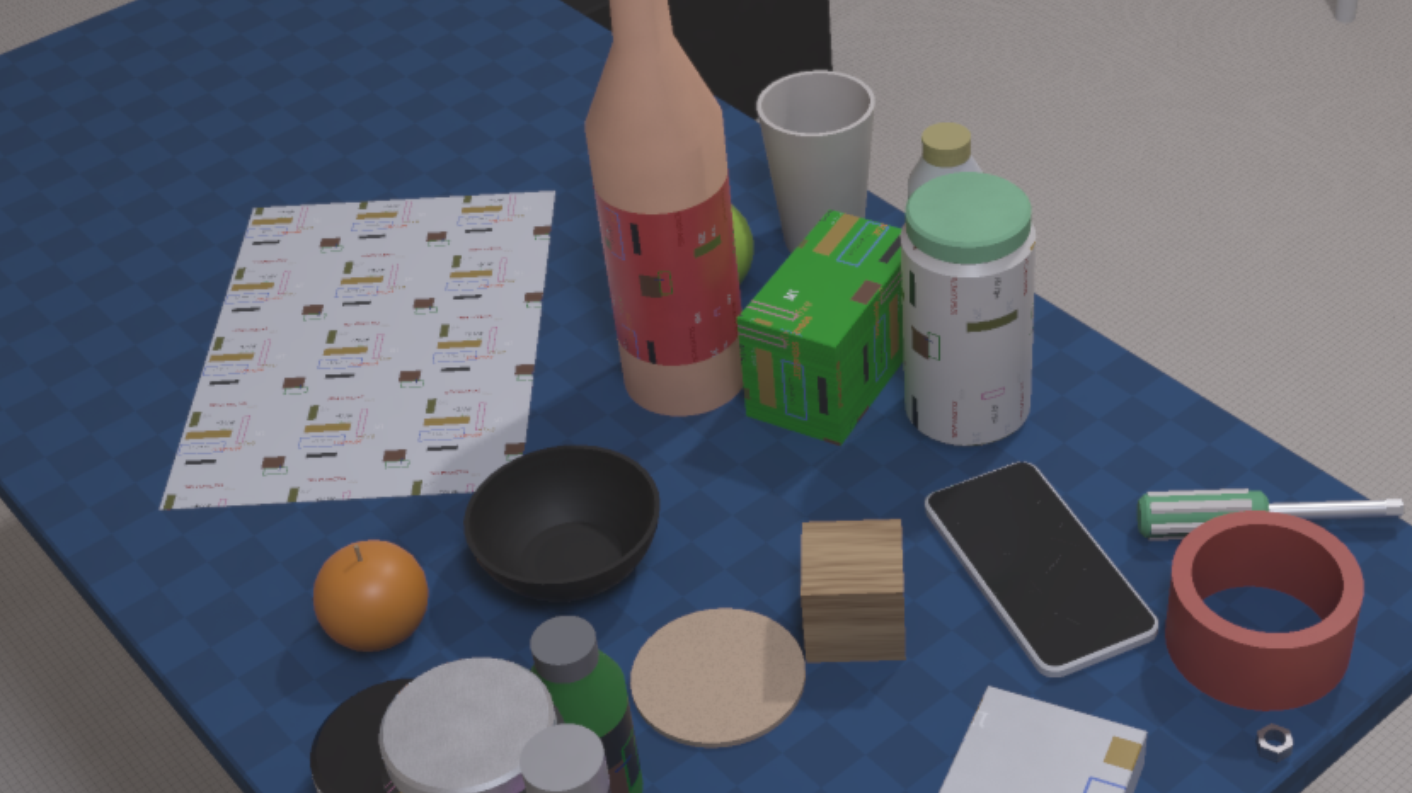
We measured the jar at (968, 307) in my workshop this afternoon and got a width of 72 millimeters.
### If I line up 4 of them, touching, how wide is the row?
288 millimeters

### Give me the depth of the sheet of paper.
1228 millimeters

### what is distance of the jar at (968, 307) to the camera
1062 millimeters

